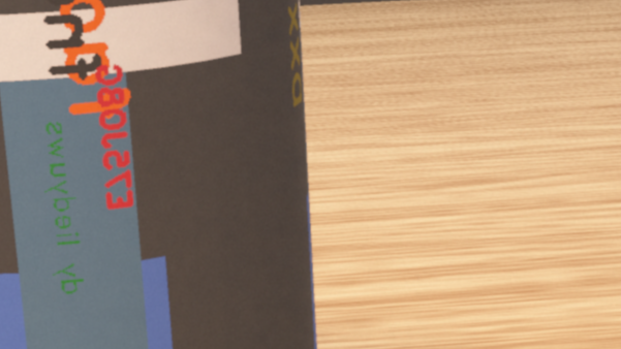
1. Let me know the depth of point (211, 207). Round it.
0.2m
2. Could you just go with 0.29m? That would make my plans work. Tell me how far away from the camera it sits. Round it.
0.2m
